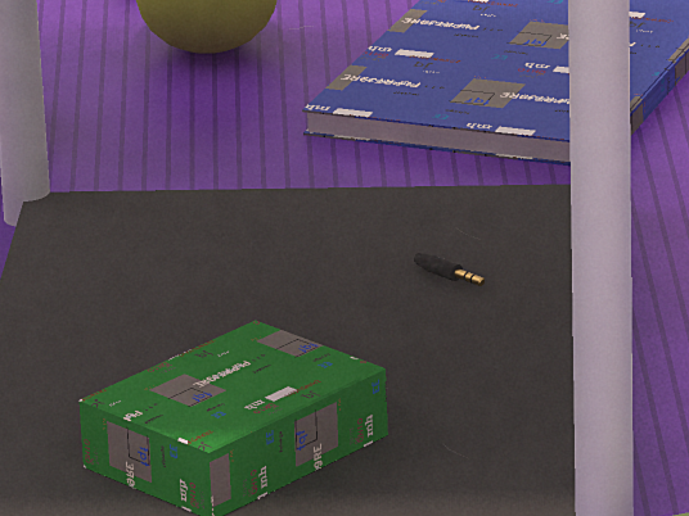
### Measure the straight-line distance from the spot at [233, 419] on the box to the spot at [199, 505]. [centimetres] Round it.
3 cm.

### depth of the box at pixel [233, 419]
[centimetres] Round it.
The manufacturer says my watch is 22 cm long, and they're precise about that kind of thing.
153 cm.

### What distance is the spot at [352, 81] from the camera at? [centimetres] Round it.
190 cm.

